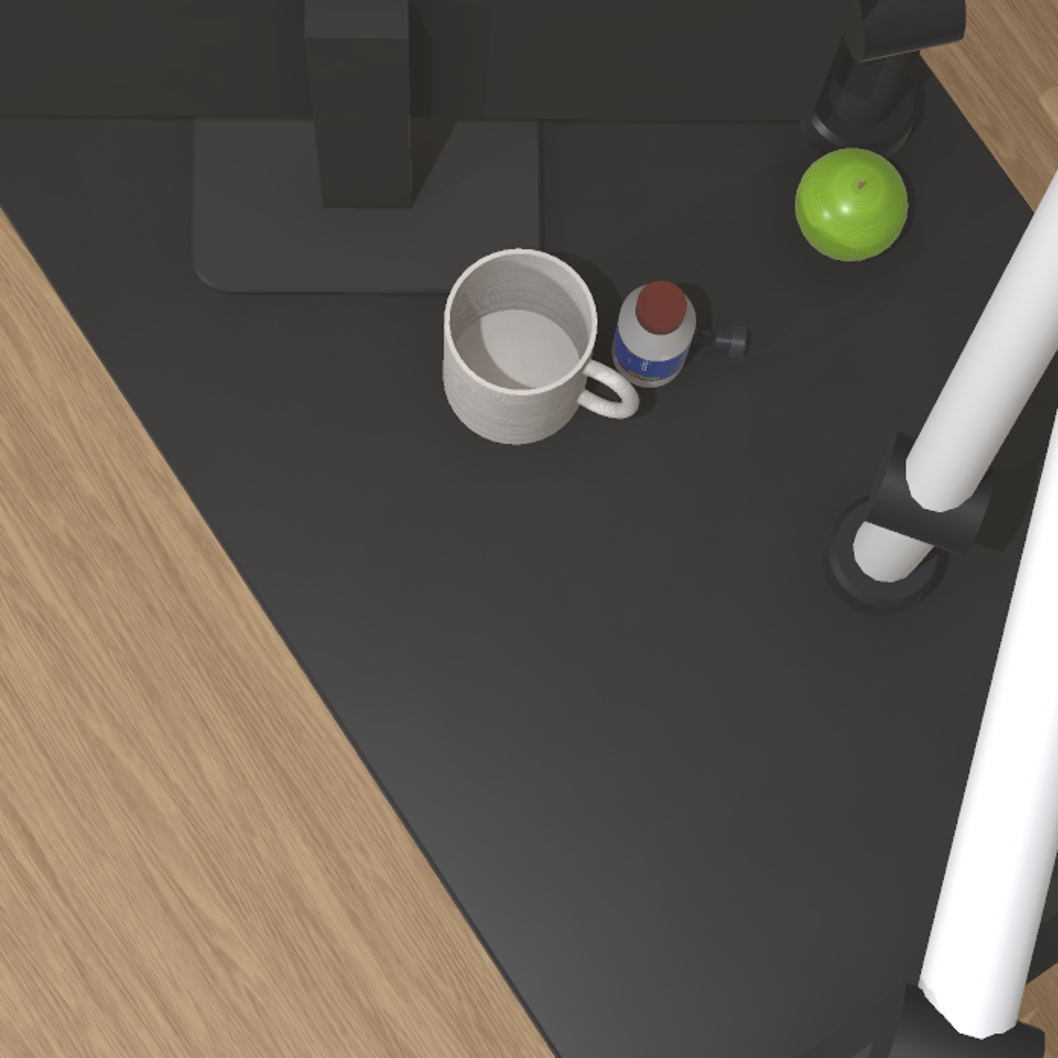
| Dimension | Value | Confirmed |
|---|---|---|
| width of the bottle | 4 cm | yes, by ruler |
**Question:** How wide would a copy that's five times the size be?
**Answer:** 20 cm

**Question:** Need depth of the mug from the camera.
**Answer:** about 150 cm

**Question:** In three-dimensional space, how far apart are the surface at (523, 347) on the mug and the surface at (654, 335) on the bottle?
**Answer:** about 10 cm

